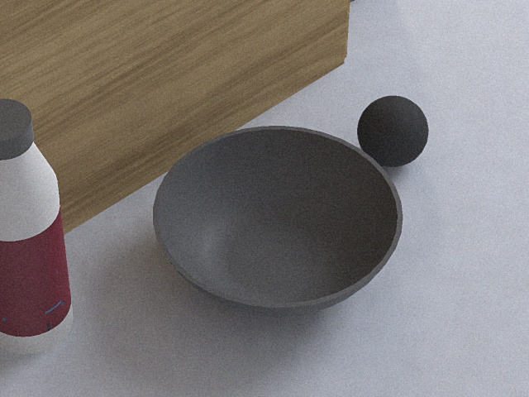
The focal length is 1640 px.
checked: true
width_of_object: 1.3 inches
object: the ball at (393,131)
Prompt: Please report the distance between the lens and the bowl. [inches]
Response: 29.9

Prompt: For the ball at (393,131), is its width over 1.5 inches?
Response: No.

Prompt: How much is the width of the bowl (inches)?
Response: 4.3

